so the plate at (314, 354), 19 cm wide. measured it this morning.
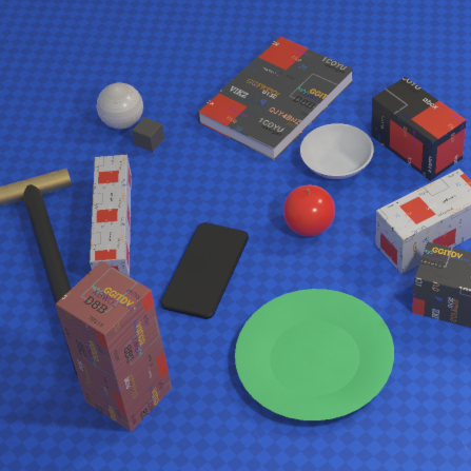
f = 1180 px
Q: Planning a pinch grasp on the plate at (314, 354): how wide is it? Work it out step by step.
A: Actual size ≈ 19.0 cm, as given
So the width is 19.0 cm.
